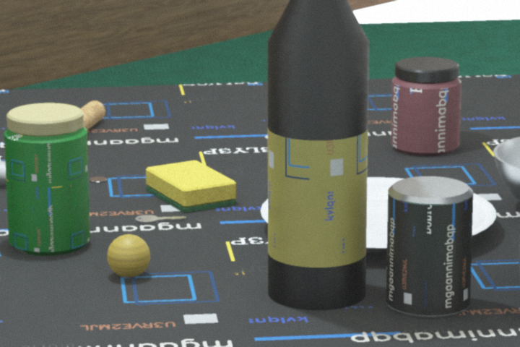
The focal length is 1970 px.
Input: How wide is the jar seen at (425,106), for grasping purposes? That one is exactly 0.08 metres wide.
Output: 0.08 metres
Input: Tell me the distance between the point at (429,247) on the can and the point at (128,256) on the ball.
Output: 0.3 metres
